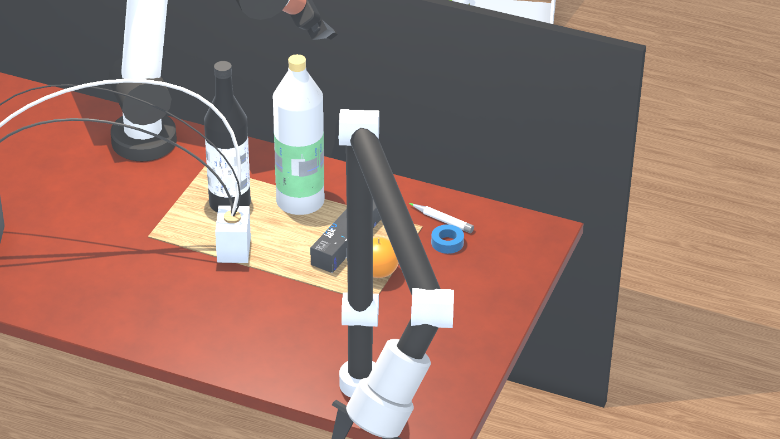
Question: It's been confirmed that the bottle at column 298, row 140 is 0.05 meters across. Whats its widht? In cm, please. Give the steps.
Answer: Real size = 5.0 cm (given)
No estimate is needed, so the answer is 5.0 cm.
